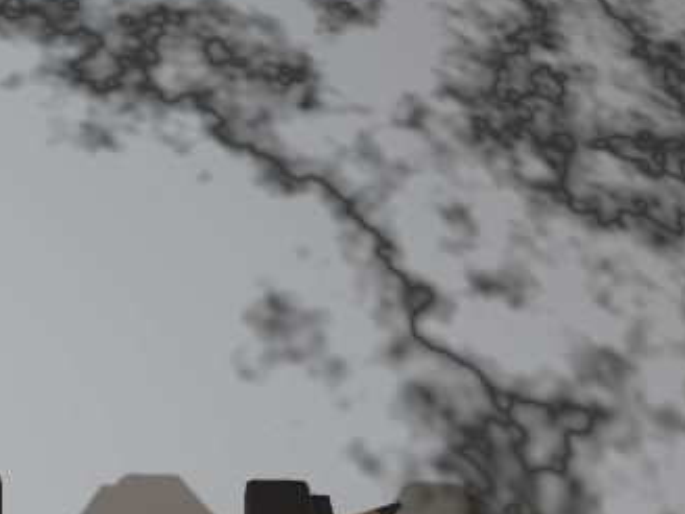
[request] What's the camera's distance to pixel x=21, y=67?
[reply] 20.7 centimeters
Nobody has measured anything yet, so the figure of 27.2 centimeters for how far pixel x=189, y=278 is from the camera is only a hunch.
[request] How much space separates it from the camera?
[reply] 18.9 centimeters
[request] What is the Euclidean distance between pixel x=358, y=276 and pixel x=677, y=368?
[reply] 6.8 centimeters
